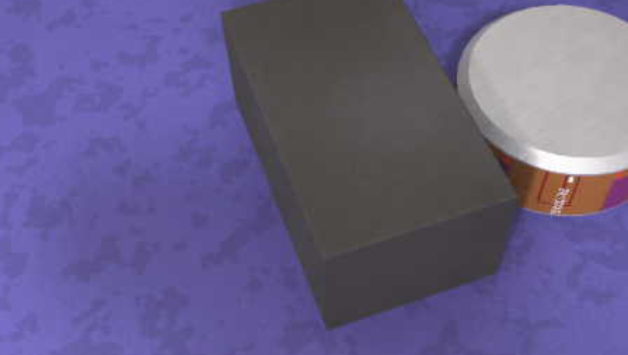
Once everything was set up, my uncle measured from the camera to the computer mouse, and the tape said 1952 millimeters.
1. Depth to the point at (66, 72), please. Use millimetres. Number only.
375
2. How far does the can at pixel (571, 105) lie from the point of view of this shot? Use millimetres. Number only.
308
